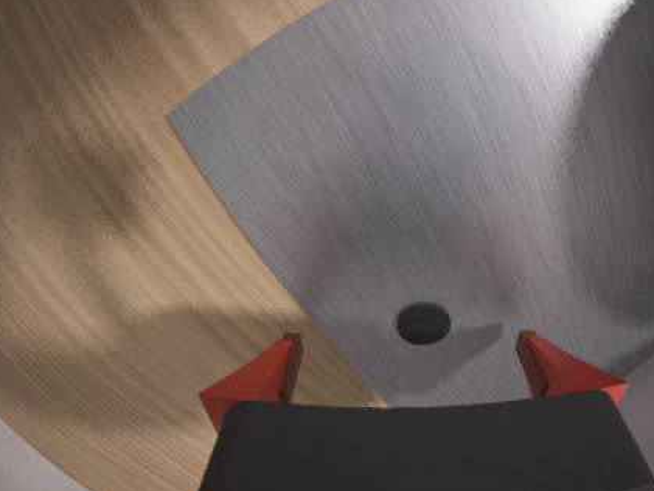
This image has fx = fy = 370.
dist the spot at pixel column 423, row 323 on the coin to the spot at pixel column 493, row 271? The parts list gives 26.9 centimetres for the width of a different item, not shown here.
3.2 centimetres
